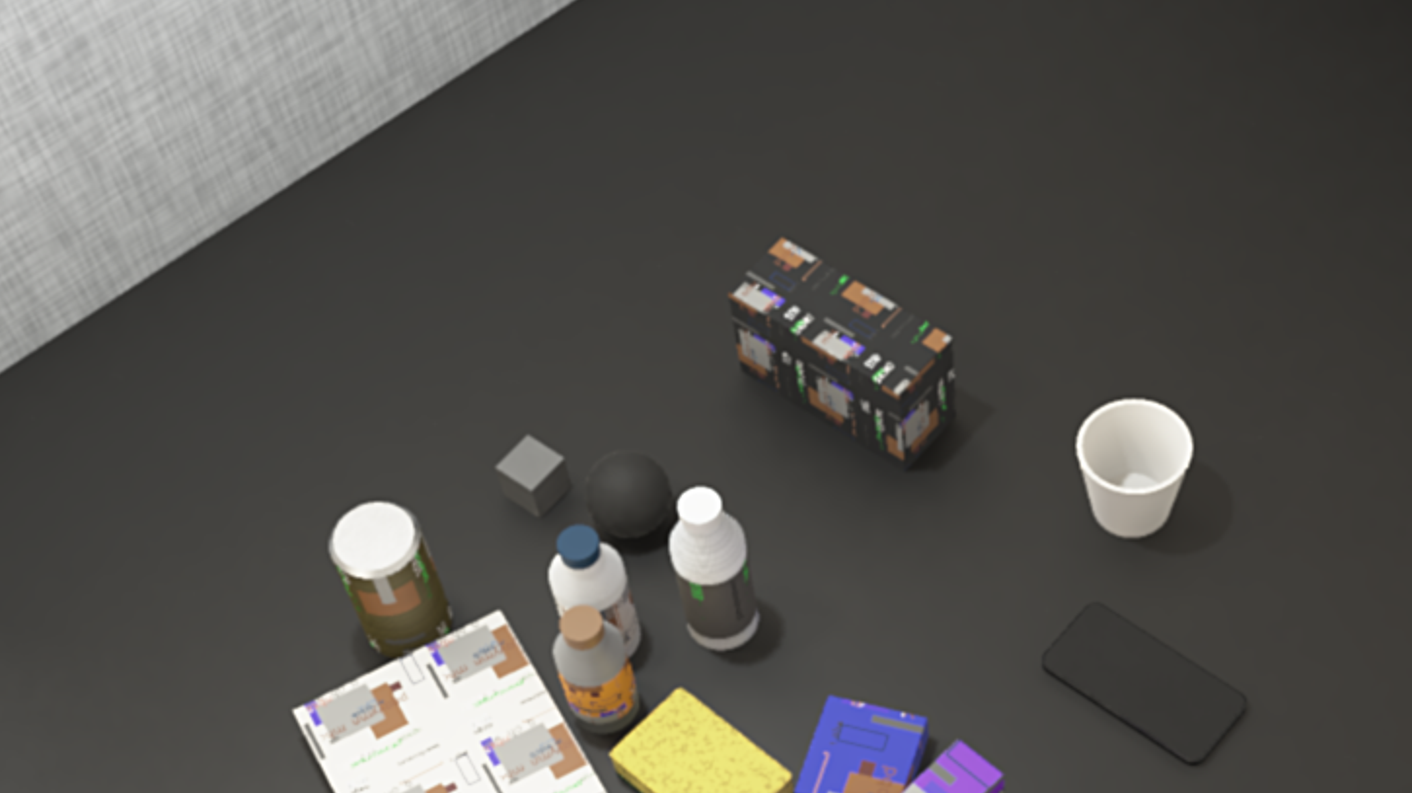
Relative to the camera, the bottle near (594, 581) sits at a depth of 1.8 m.
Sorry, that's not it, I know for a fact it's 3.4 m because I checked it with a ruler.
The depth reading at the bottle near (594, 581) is 3.4 m.
